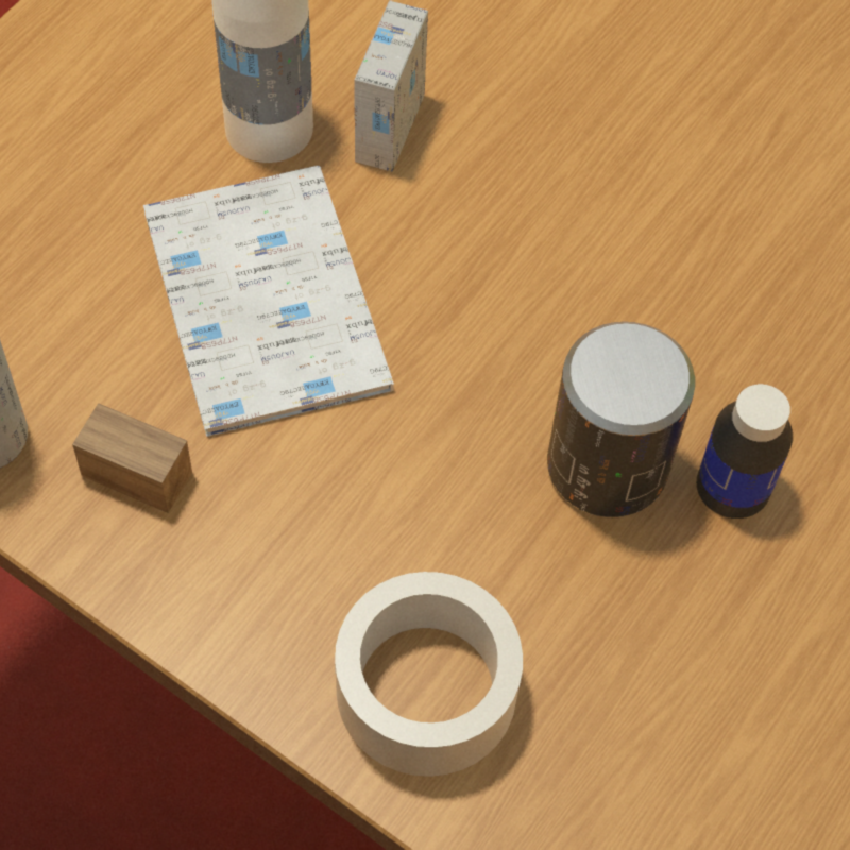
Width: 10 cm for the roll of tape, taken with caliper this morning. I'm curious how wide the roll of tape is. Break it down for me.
True span ≈ 10.0 cm, as given
Answer: 10.0 cm
